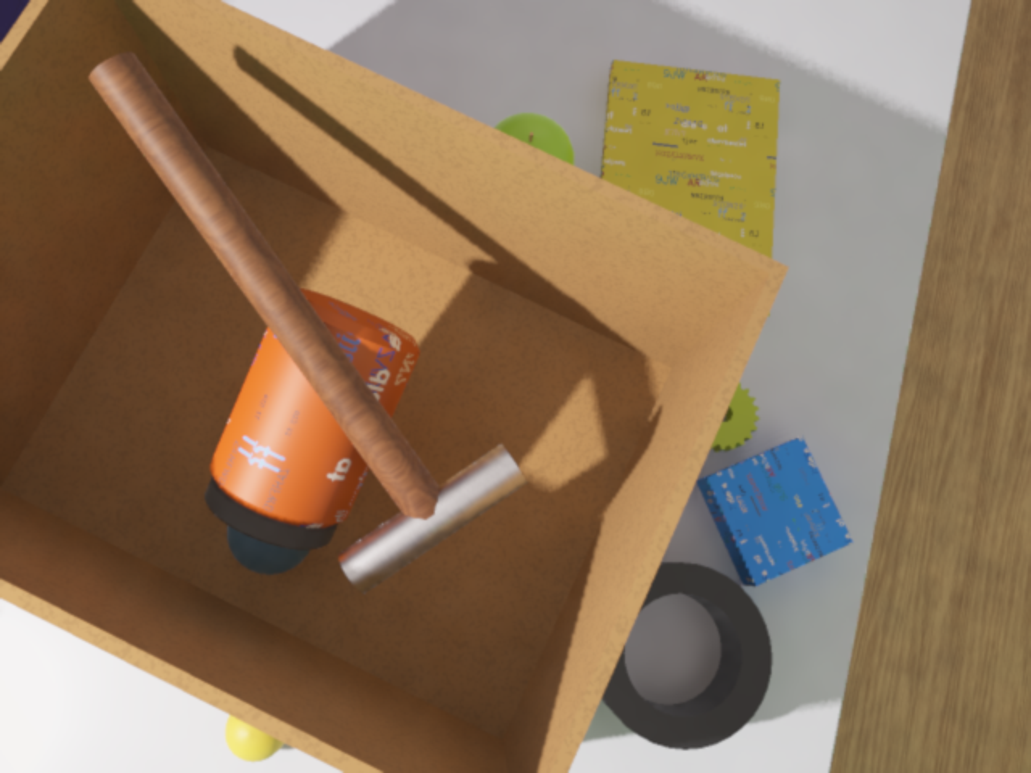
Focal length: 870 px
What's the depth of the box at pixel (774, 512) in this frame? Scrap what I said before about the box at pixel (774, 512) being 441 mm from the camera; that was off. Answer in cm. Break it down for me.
Physical size ≈ 8.0 cm
Edge pixels: (720, 536), (826, 488)
Size in the image = √((826 - 720)² + (536 - 488)²) = 116 px
Distance from the camera = focal length × physical size / size in the image = 870 × 8.0 / 116 = 60.0 cm
